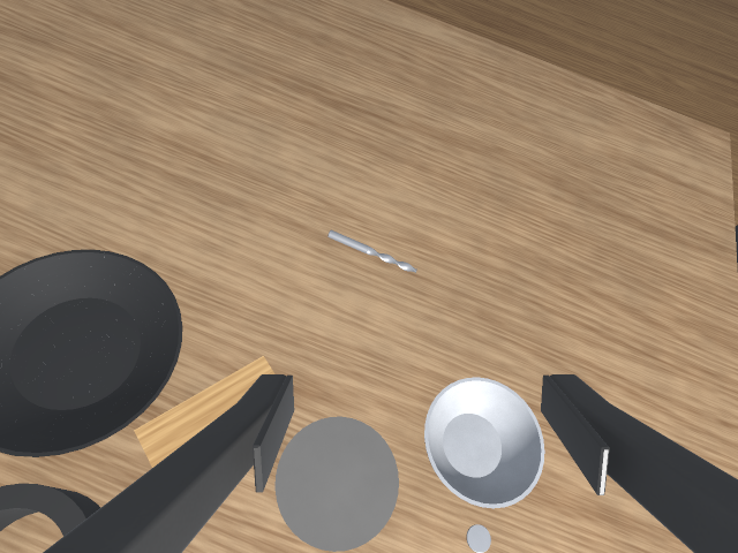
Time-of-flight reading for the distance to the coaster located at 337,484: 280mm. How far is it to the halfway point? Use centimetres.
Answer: 14 centimetres.
